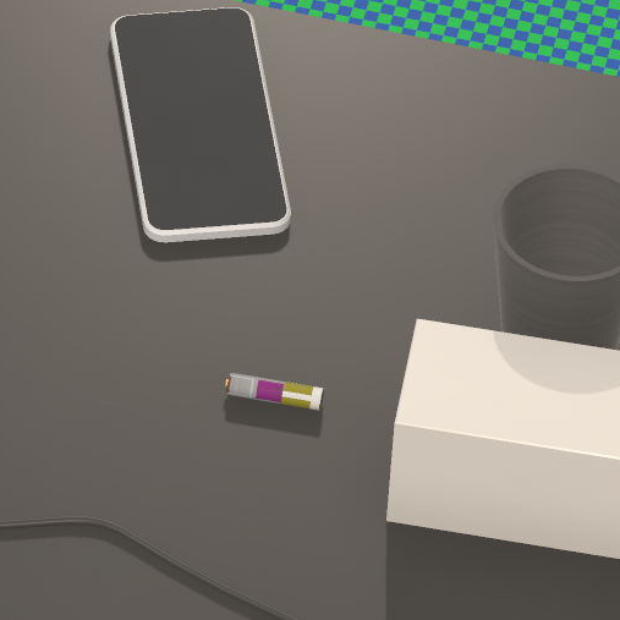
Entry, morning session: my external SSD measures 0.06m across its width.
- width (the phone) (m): 0.07
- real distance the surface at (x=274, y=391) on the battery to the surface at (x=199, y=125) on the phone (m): 0.17
